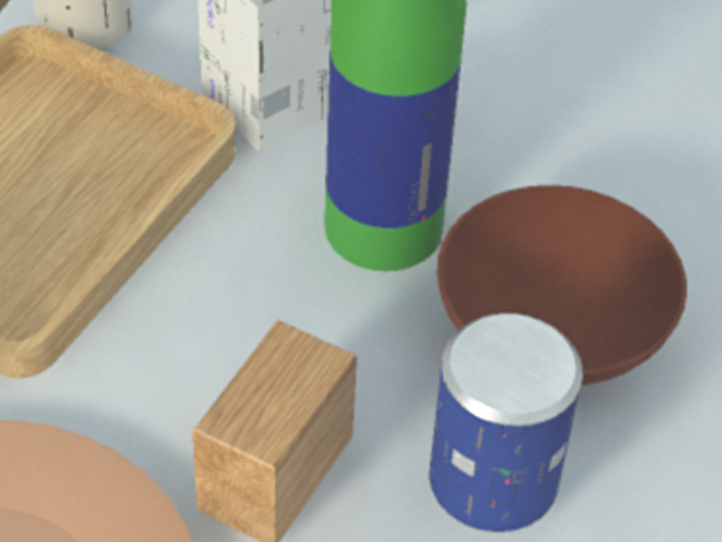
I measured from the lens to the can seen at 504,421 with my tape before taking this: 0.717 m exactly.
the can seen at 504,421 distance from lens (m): 0.717
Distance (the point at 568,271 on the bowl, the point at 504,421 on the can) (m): 0.174
